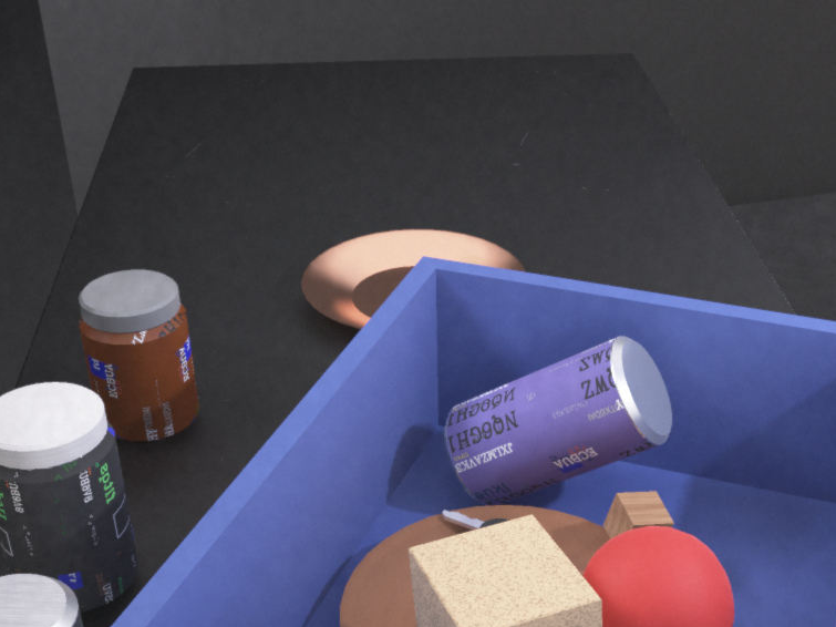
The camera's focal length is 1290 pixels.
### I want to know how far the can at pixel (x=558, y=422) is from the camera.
roughly 724 millimetres

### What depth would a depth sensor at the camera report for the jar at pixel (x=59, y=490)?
roughly 660 millimetres

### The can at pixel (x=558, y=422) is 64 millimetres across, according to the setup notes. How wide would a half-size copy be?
32 millimetres

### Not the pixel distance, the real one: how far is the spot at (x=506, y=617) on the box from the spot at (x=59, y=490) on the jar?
roughly 256 millimetres

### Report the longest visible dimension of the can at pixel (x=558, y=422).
roughly 132 millimetres

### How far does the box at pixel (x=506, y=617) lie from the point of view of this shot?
roughly 545 millimetres

